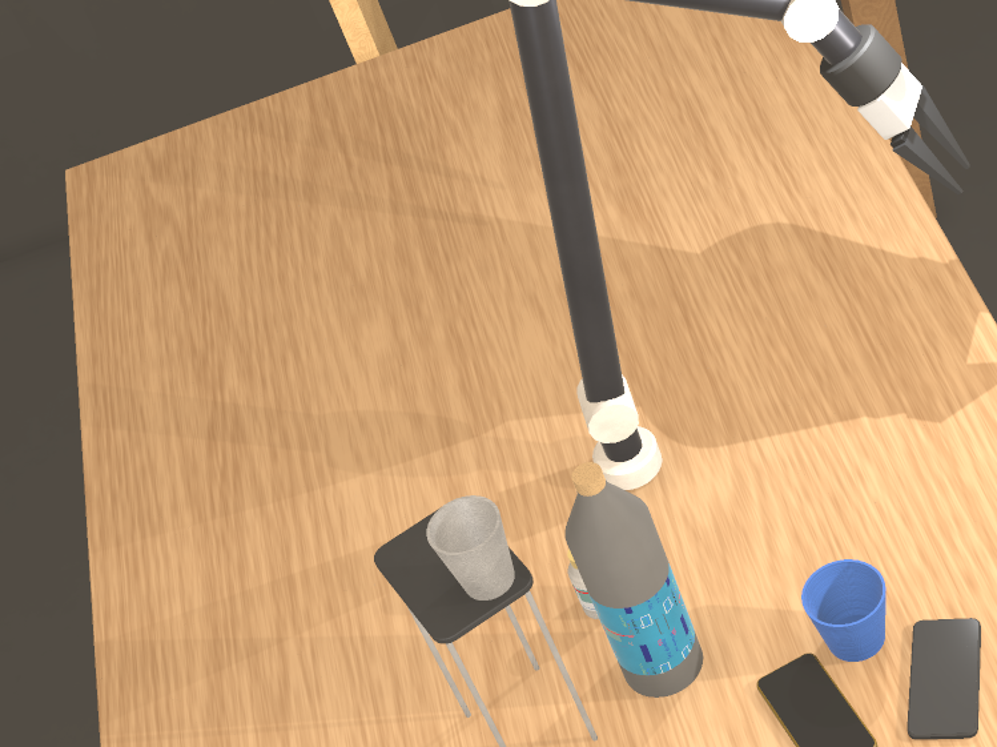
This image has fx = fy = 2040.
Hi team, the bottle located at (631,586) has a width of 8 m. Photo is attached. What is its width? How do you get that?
8 m can't be right, so I'll go by the picture.
Distance: about 204.2 cm
Endpoints: (590, 595), (667, 562)
Size in the image = sqrt((667 - 590)^2 + (595 - 562)^2) = 84 px
Actual size = distance * size in the image / focal length = 204.2 * 84 / 2040 = 8.4 cm
